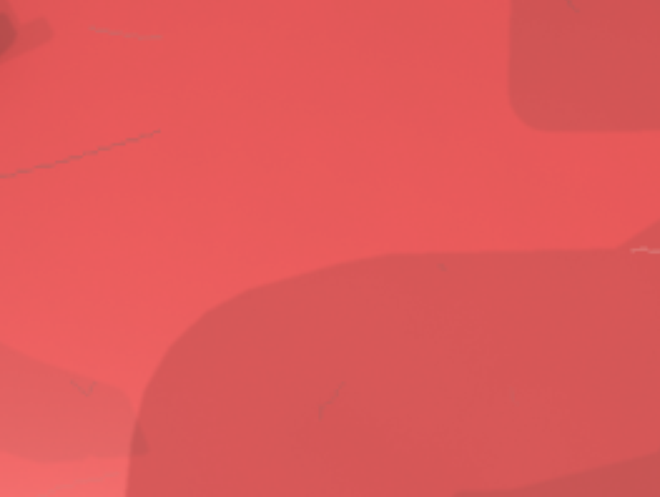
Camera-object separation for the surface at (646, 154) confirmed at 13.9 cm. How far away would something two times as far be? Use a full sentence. Going by the figure you gave, it's 27.8 cm.
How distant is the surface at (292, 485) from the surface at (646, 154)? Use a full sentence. Taking depth into account, the surface at (646, 154) and the surface at (292, 485) are 6.8 cm apart.
